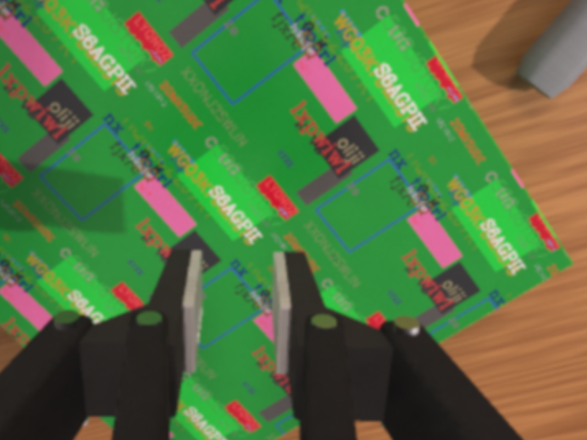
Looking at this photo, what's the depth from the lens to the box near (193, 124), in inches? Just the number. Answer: 6.4
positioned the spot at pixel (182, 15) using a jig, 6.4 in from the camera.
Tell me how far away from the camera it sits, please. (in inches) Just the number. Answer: 6.4
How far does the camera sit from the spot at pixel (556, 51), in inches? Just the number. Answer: 8.4
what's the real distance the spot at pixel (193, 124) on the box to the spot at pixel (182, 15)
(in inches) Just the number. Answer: 1.2
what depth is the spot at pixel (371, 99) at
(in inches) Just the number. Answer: 6.9
